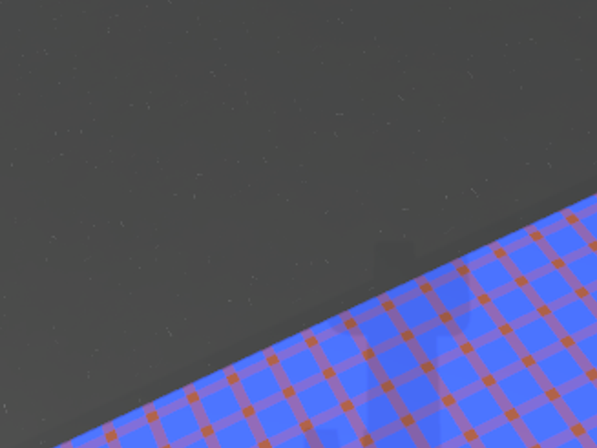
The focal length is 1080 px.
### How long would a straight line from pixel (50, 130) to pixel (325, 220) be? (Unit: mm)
414

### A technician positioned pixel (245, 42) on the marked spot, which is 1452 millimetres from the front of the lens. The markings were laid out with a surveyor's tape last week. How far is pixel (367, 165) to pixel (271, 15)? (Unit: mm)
329

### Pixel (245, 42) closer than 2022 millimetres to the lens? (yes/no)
yes

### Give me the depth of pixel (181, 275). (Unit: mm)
1203

